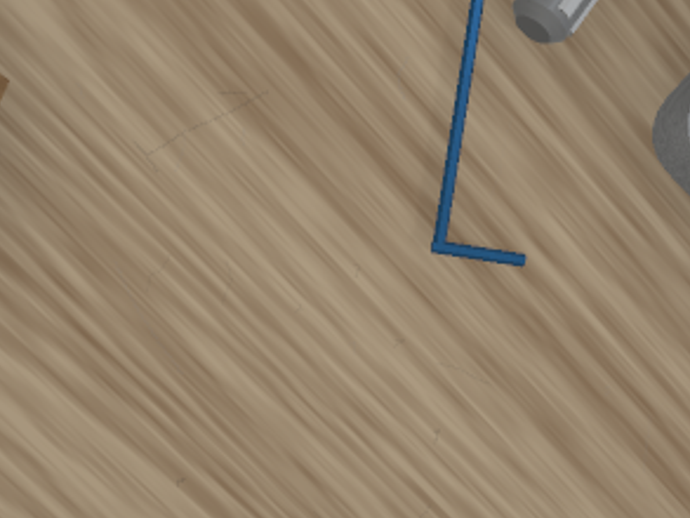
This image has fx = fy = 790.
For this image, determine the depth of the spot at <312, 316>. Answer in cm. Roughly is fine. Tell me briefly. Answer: 22 cm from the camera.
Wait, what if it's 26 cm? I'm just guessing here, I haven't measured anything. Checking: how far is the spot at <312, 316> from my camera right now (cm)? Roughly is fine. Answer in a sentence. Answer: Its depth is about 22 cm.
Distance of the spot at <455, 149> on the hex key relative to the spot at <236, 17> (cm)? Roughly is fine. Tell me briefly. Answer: About 7 cm.
